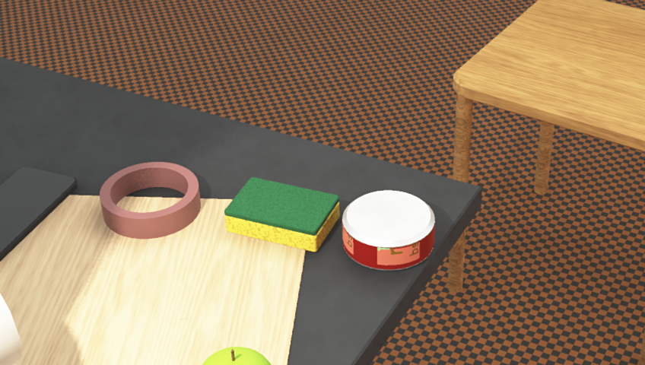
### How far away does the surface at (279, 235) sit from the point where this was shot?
about 1.009 metres

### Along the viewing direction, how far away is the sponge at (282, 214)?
about 1.013 metres

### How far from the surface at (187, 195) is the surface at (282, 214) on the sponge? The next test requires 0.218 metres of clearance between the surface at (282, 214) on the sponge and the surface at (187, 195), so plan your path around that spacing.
about 0.1 metres

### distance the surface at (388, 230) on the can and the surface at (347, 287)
about 0.063 metres

